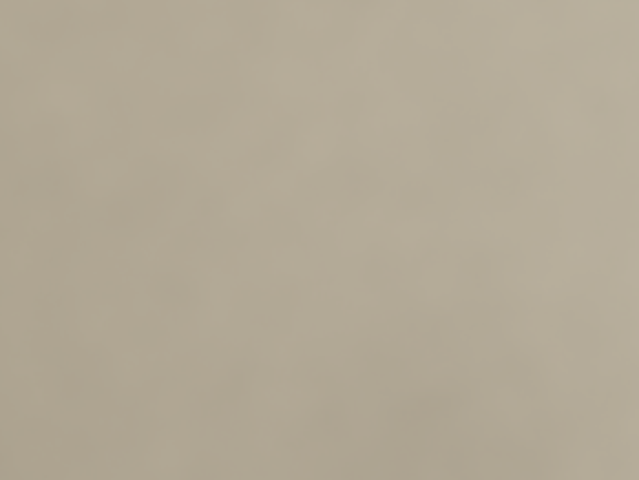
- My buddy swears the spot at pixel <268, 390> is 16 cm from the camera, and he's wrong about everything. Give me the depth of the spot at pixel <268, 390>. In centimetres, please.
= 20.5
